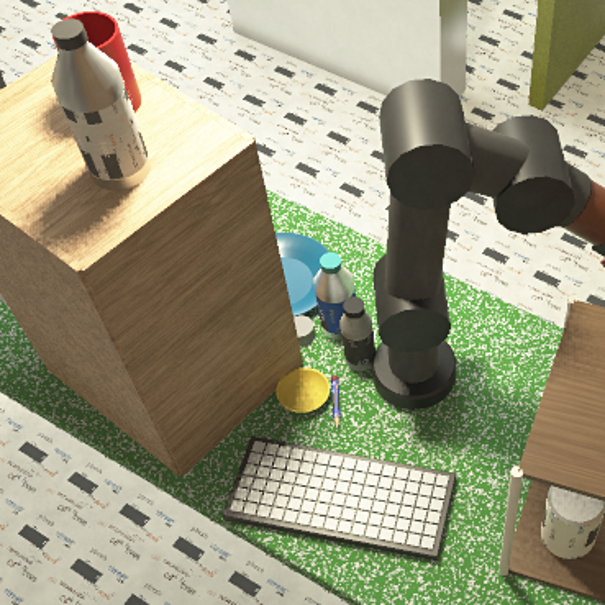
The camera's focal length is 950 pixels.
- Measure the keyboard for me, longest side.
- 299 mm
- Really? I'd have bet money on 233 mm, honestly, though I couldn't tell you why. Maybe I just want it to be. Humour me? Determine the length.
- 299 mm
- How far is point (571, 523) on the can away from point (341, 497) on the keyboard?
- 325 mm
